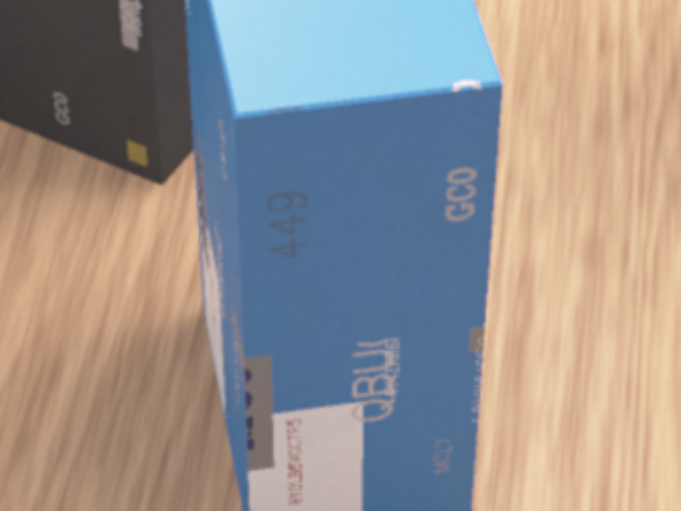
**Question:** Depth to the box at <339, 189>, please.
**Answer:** Approx. 20.7 inches

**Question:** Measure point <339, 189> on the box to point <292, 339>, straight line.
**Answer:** Approx. 2 inches

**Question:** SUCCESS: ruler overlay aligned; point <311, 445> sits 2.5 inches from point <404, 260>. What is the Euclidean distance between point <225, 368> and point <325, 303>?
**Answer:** Approx. 2.9 inches

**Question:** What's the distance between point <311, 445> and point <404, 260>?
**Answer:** 2.5 inches

